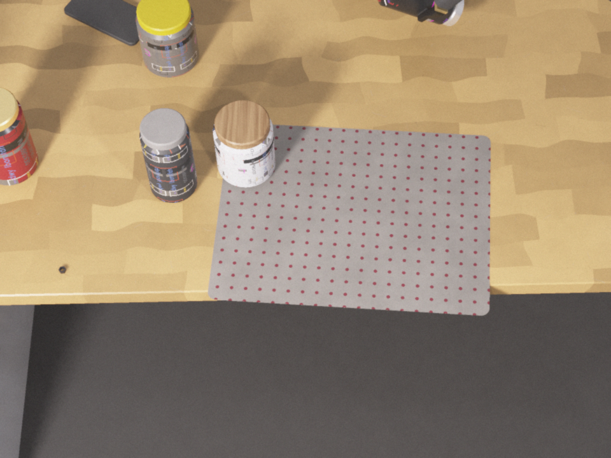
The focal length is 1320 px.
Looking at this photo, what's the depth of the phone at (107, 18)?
2.14 metres
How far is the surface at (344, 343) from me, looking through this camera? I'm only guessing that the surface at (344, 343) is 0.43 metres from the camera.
2.85 metres
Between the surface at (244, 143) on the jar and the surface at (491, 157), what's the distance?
0.38 metres
